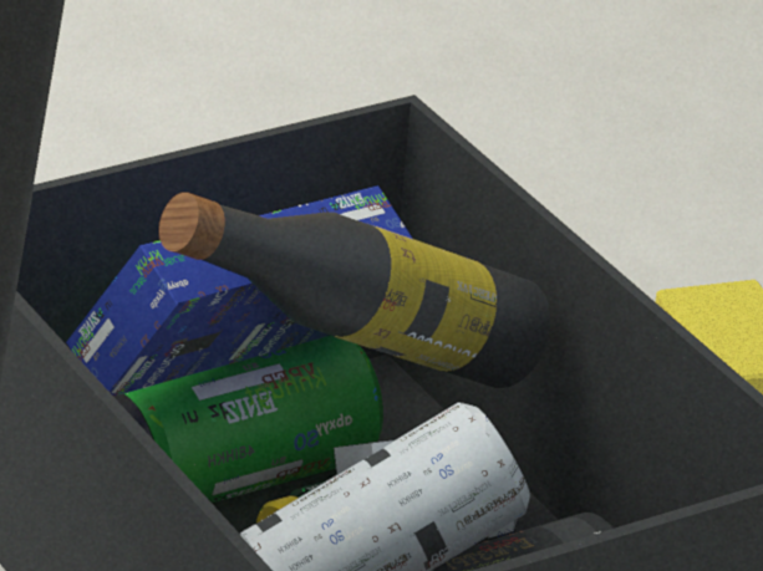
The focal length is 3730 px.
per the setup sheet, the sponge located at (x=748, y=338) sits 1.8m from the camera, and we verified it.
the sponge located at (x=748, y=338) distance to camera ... 1.8m
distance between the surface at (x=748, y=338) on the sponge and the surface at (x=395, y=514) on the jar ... 0.3m
